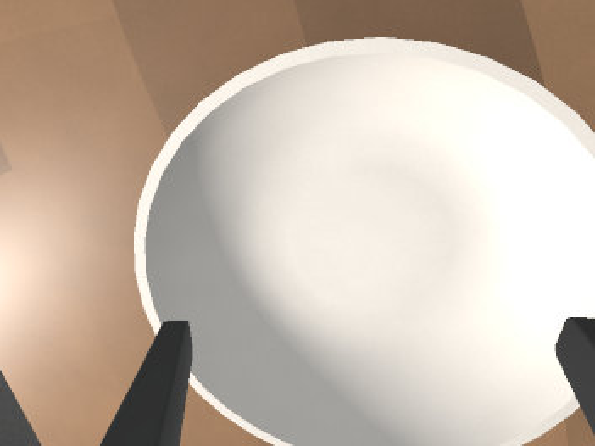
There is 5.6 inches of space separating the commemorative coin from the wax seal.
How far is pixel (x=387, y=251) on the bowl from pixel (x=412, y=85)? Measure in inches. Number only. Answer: 2
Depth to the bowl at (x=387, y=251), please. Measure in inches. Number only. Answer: 5.8
